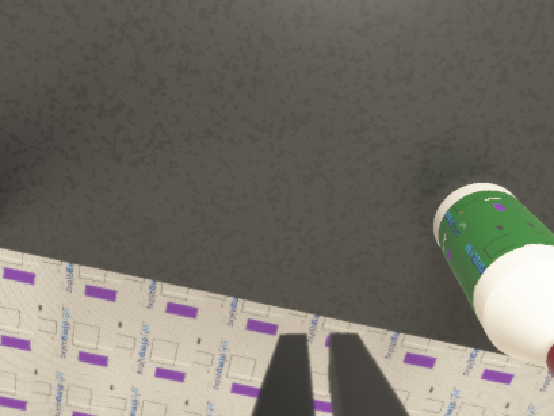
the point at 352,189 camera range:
40 centimeters
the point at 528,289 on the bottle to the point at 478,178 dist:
13 centimeters
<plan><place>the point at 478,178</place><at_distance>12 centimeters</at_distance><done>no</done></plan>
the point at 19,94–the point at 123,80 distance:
8 centimeters
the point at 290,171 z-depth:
39 centimeters
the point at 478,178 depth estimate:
39 centimeters
